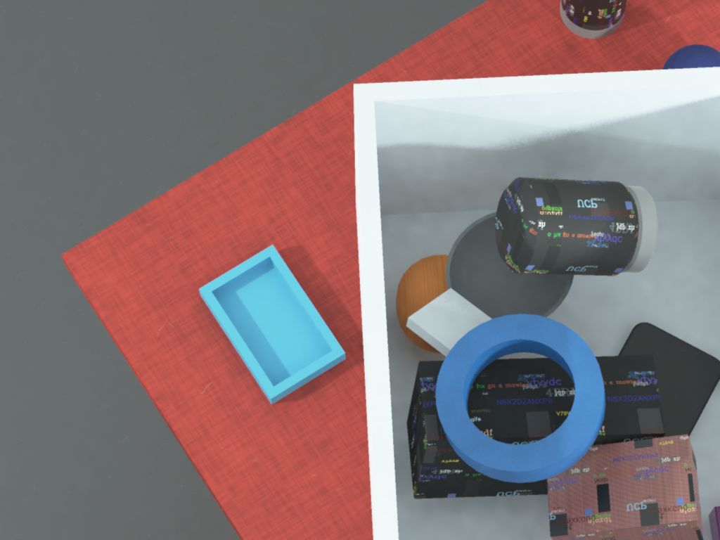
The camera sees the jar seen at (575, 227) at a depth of 1.42 metres.
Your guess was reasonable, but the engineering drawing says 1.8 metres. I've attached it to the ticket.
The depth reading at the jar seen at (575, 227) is 1.8 metres.
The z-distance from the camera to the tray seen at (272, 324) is 2 metres.
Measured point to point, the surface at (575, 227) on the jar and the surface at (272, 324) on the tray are 0.35 metres apart.
